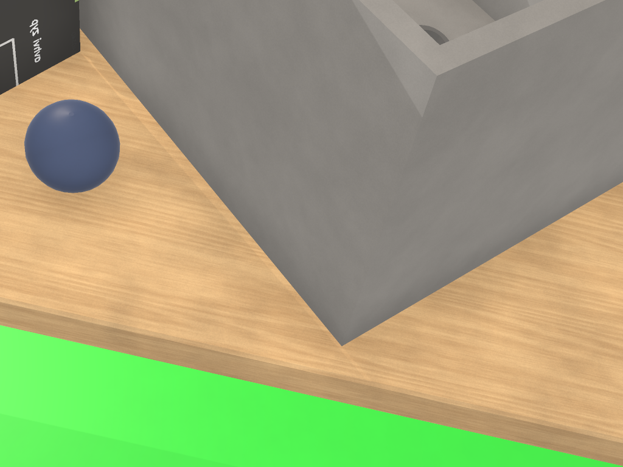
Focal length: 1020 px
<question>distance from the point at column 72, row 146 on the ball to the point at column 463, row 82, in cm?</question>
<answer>Approximately 25.3 cm.</answer>
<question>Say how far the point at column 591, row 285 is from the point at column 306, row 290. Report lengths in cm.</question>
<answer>Approximately 19 cm.</answer>
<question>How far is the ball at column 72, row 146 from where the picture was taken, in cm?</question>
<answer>Approximately 59.2 cm.</answer>
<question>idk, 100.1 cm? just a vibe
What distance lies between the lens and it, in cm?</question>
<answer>Approximately 59.2 cm.</answer>
